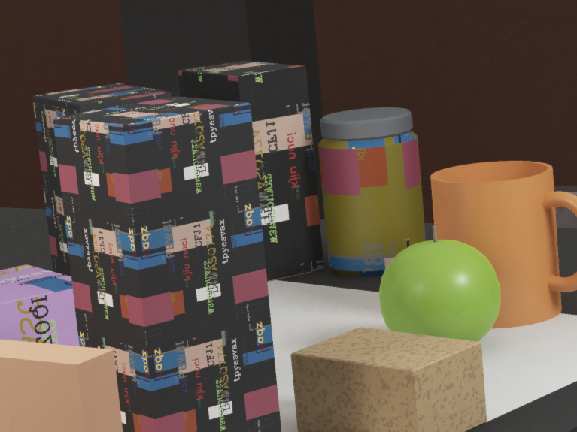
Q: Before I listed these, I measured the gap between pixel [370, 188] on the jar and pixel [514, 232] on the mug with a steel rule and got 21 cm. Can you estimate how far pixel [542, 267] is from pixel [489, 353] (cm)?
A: 9.5
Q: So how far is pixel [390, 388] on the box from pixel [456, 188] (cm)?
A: 27.5
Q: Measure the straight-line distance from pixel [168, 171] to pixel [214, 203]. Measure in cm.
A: 3.4
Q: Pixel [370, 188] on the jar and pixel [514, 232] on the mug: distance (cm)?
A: 21
